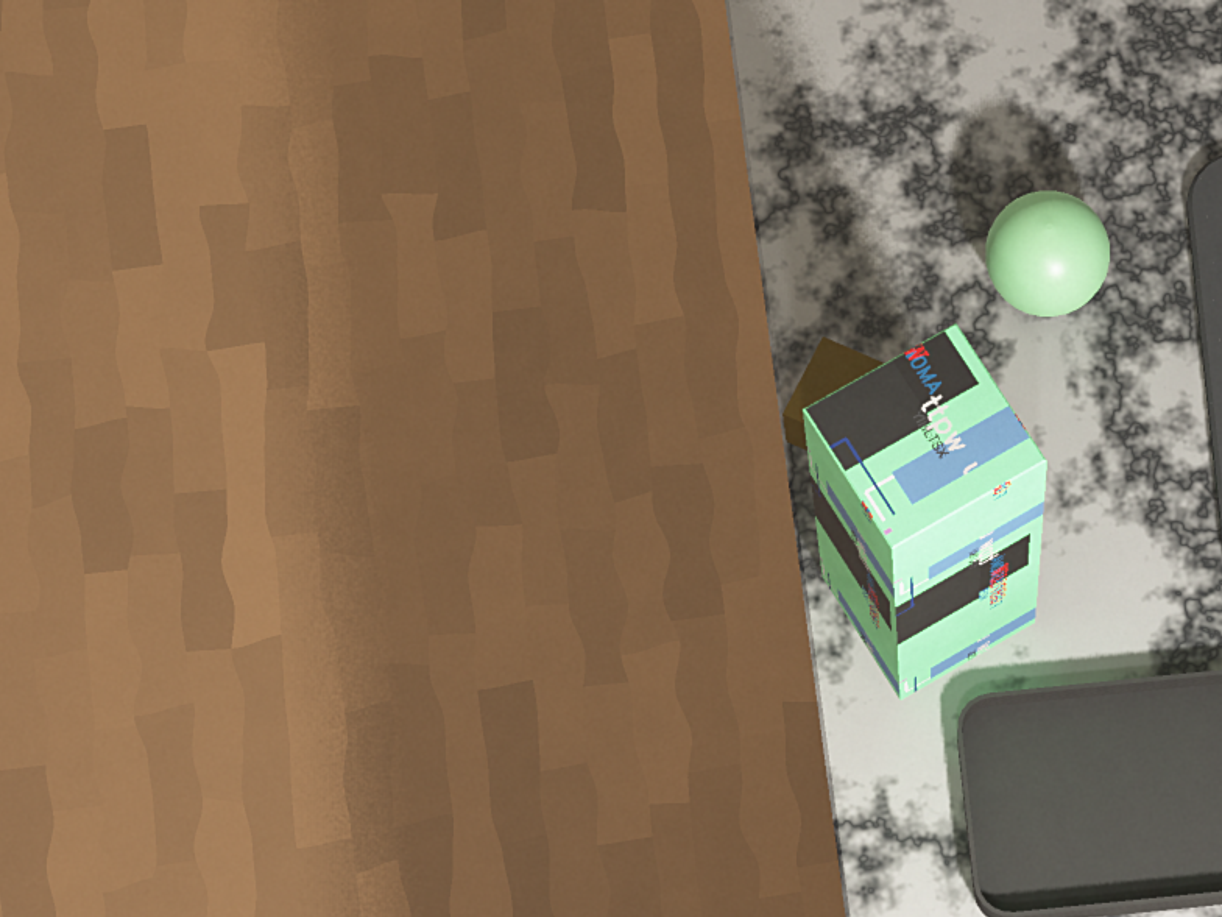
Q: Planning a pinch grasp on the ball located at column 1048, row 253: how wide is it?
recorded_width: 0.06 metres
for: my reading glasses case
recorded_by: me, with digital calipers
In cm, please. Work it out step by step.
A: Distance from the camera ≈ 147.4 cm
Opposite edges: (985, 253), (1108, 253)
Apparent span = 1108 − 985 = 123 px
Focal length ≈ 3280 px
True span = distance from the camera × apparent span / focal length = 147.4 × 123 / 3280 = 5.5 cm
